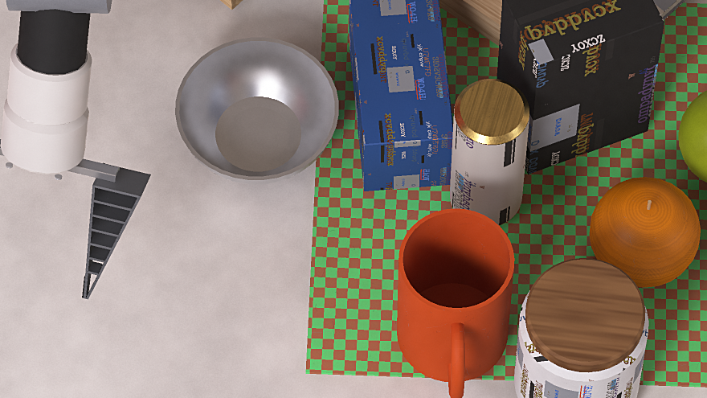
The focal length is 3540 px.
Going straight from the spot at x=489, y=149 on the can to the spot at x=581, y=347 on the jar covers 0.16 metres.
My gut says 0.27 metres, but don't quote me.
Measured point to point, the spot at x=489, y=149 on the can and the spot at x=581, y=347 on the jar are 0.16 metres apart.
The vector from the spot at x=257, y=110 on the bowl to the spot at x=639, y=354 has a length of 0.38 metres.
